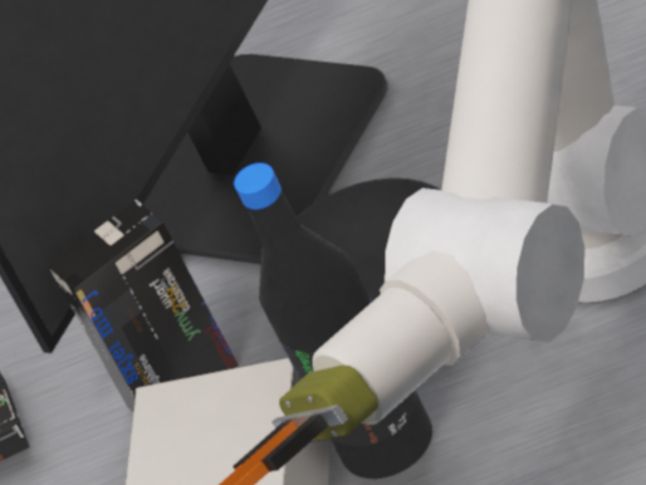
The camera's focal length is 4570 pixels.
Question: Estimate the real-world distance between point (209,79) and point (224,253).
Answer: roughly 0.14 m

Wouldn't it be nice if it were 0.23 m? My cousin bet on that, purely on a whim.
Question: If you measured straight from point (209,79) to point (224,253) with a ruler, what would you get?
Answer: roughly 0.14 m

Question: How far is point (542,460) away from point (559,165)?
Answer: roughly 0.23 m

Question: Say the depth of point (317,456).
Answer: roughly 3.52 m

